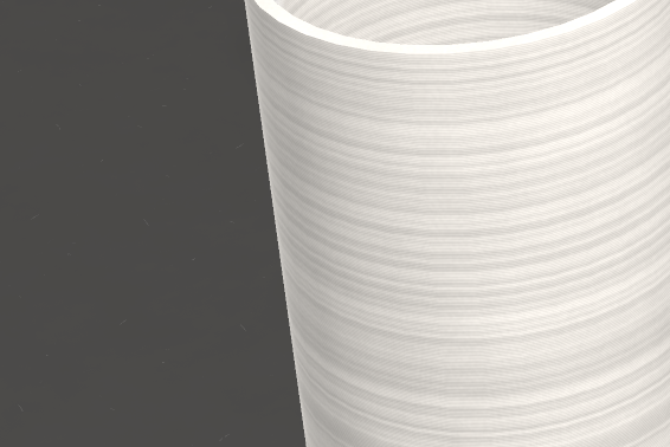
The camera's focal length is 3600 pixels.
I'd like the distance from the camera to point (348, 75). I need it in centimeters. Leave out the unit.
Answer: 62.3
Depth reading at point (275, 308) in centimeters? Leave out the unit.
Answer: 271
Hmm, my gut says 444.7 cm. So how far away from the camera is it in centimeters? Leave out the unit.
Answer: 271
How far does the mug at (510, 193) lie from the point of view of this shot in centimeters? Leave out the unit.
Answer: 62.9
